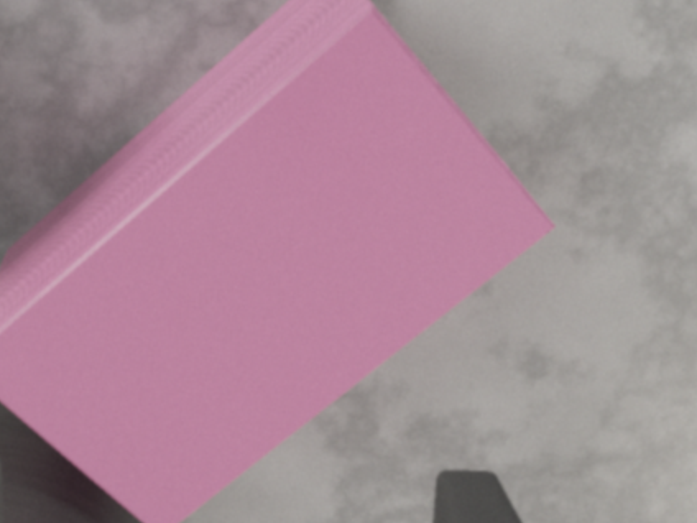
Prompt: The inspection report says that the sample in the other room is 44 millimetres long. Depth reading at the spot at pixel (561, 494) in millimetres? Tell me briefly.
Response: 350 millimetres from the camera.

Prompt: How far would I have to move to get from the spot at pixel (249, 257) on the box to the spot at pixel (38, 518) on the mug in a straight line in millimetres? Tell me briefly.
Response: Roughly 80 millimetres.

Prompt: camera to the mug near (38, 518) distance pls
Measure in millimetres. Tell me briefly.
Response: Its depth is about 249 millimetres.

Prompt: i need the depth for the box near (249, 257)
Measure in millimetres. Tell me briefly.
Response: Estimated at 233 millimetres.

